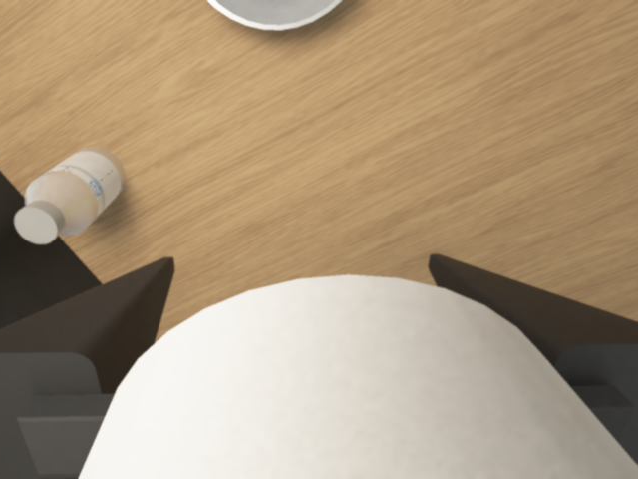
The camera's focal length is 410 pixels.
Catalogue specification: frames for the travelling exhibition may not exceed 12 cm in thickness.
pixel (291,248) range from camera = 44 cm
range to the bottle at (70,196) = 30 cm
